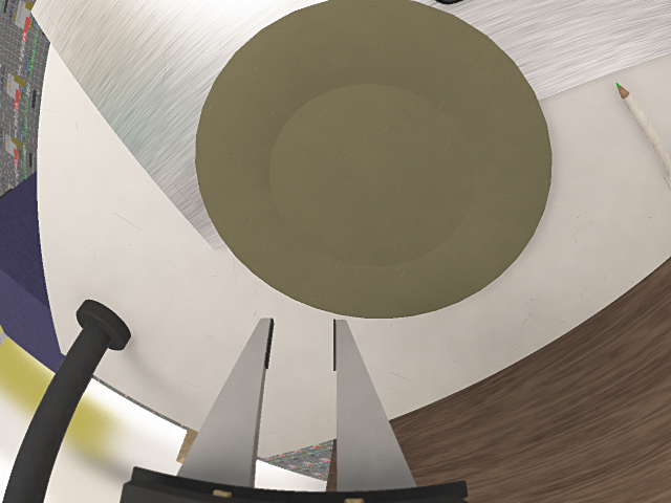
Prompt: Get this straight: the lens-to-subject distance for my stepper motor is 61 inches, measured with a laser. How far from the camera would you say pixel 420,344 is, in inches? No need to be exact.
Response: Close to 13 inches.

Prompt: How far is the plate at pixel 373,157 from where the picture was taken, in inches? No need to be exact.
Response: About 8 inches from the camera.

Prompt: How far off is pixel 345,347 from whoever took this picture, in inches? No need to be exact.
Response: Pixel 345,347 sits about 5 inches away.

